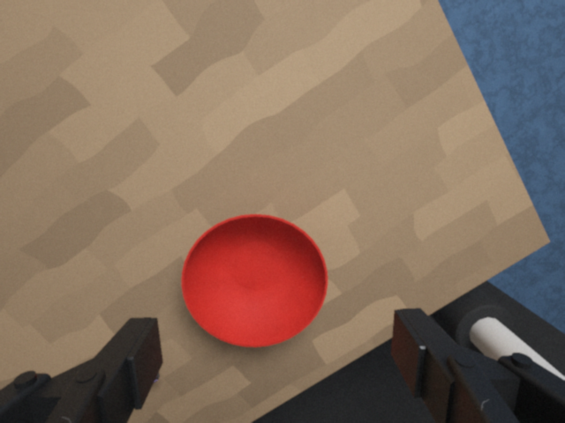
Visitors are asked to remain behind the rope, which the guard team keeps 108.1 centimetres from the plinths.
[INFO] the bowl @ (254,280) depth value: 46 centimetres
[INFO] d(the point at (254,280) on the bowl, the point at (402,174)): 25 centimetres
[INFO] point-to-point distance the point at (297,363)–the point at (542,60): 134.8 centimetres
